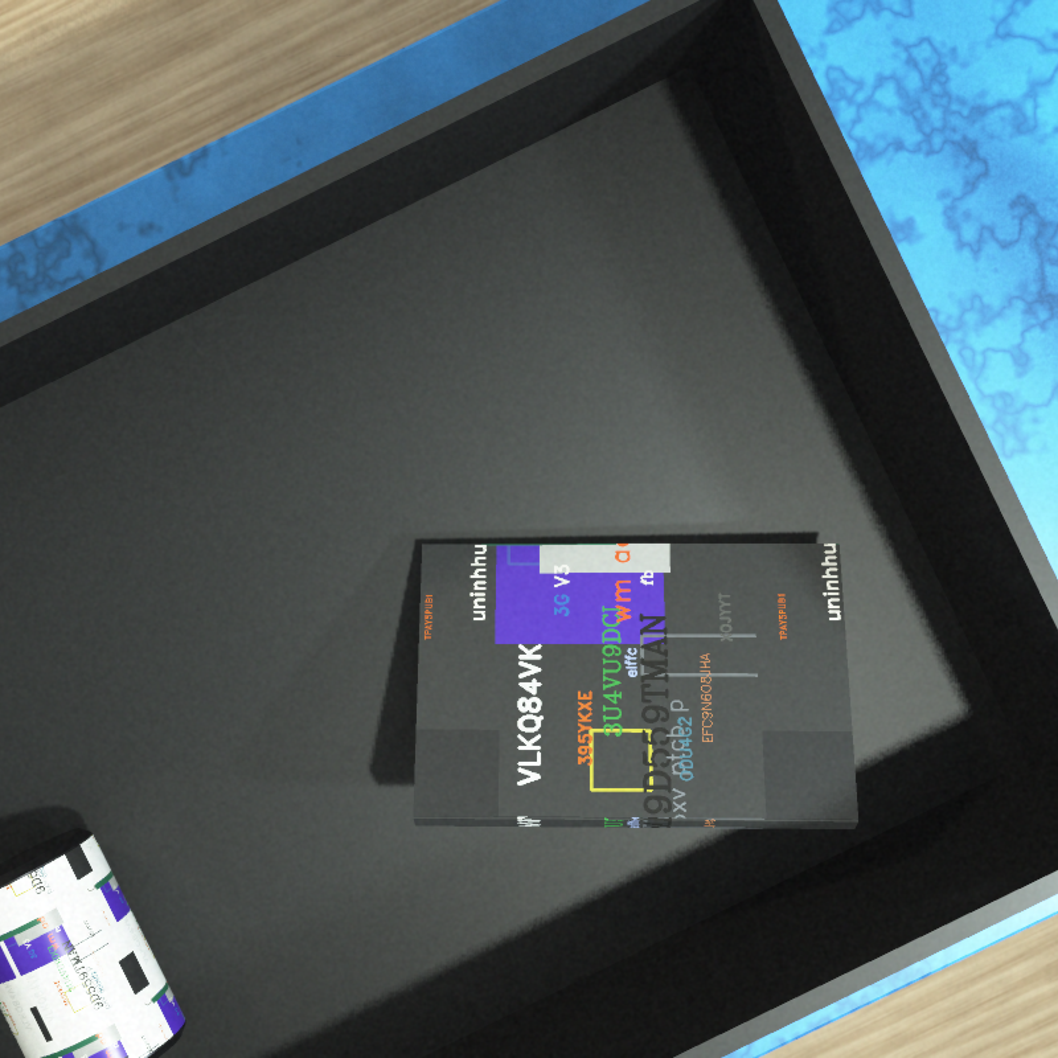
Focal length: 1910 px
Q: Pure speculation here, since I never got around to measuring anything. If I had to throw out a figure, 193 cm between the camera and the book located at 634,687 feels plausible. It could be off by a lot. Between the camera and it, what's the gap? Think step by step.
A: True size ≈ 20.1 cm
Opposite edges: (418, 686), (848, 686)
Size in the image = 848 - 418 = 430 px
Distance from the camera = focal length · true size / size in the image = 1910 · 20.1 / 430 = 89.3 cm
